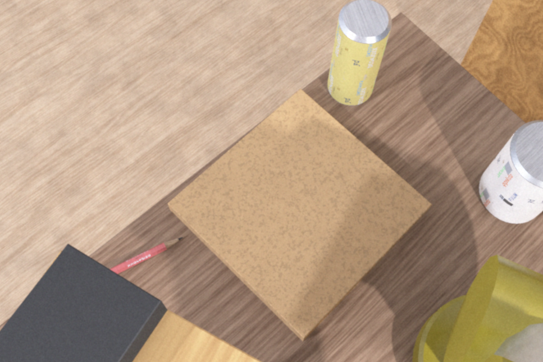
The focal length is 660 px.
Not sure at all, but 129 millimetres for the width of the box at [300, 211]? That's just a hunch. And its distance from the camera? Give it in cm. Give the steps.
Real size ~ 19.5 cm
Edges: (234, 145), (367, 273)
Size in the image = sqrt((367 - 234)**2 + (273 - 145)**2) = 185 px
Distance from the camera = focal length * real size / size in the image = 660 * 19.5 / 185 = 69.6 cm
